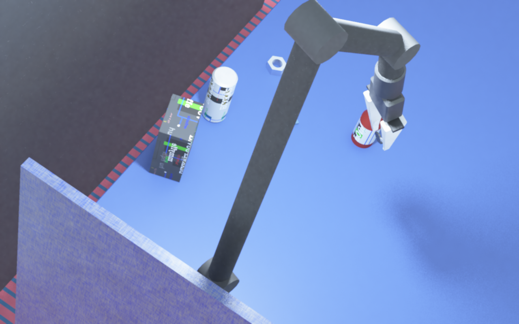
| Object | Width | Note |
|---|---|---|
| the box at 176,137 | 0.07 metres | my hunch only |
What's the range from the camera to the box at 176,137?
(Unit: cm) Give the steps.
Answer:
Real span ≈ 6.7 cm
Endpoints: (158, 132), (192, 143)
Apparent span = sqrt((192 - 158)^2 + (143 - 132)^2) = 36 px
Focal length ≈ 1000 px
Distance from the camera = focal length * real span / apparent span = 1000 * 6.7 / 36 = 186.1 cm
